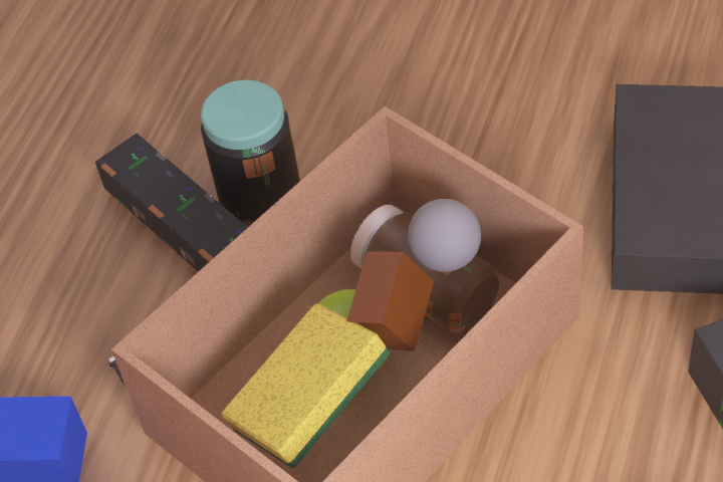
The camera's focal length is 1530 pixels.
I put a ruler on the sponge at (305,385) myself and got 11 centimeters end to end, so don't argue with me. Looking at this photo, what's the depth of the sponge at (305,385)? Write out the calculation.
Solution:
Physical size ≈ 11.0 cm, as given
Endpoints: (255, 443), (355, 323)
Apparent size = √((355 - 255)² + (443 - 323)²) = 156 px
Depth = focal length × physical size / apparent size = 1530 × 11.0 / 156 = 107.9 cm
